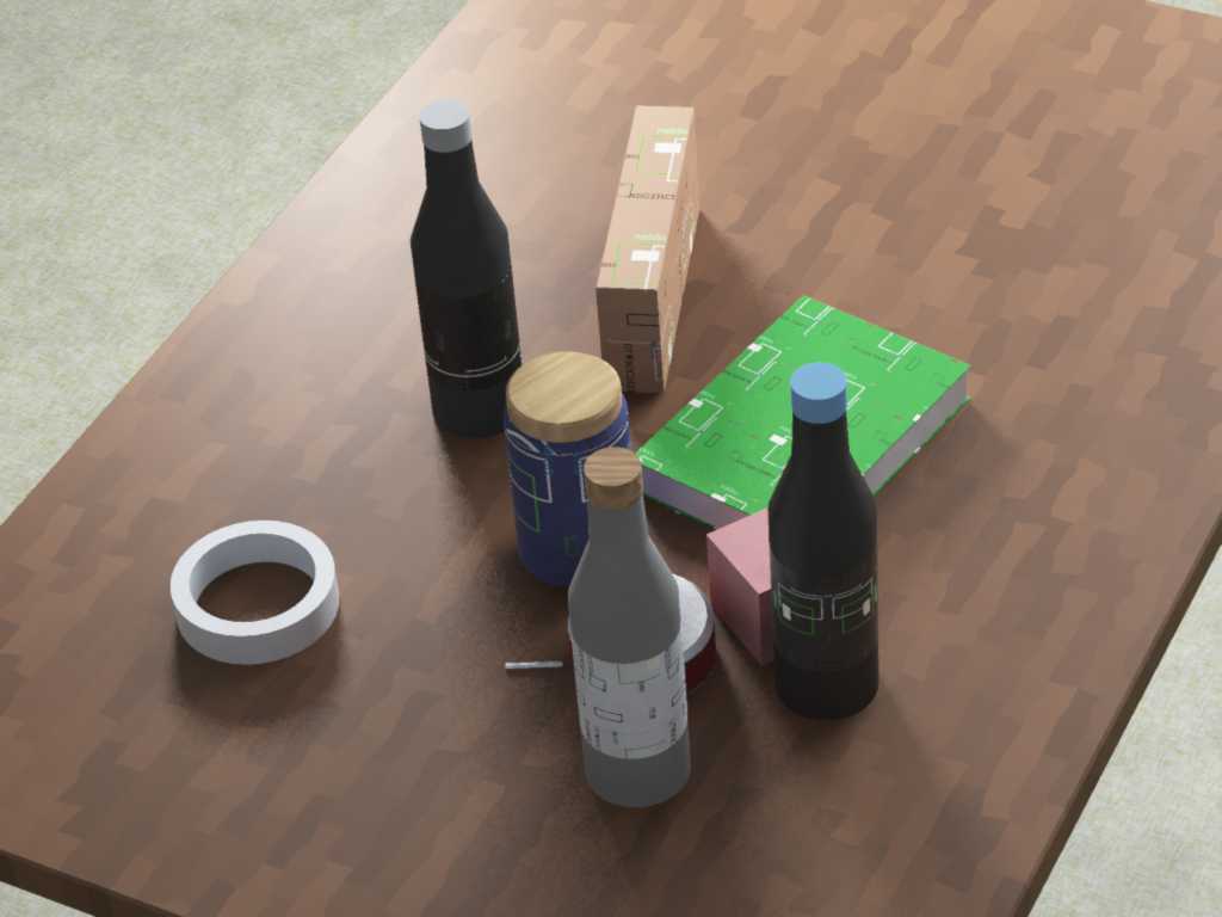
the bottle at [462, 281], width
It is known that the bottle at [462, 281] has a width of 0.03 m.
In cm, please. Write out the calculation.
Physical size = 3.0 cm, as given
No estimate is needed, so the answer is 3.0 cm.
